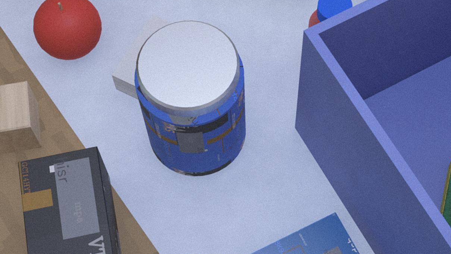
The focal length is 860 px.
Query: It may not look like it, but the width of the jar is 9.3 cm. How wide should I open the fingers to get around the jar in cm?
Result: 9.3
